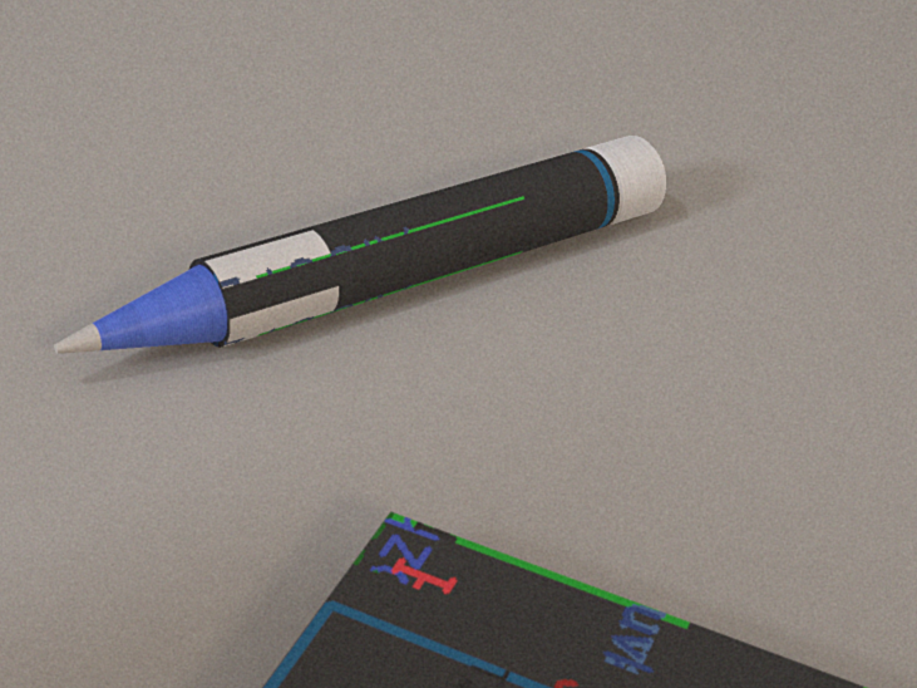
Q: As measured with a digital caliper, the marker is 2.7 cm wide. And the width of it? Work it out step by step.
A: Actual size: about 2.7 cm (from the question)
So the width is 2.7 cm.
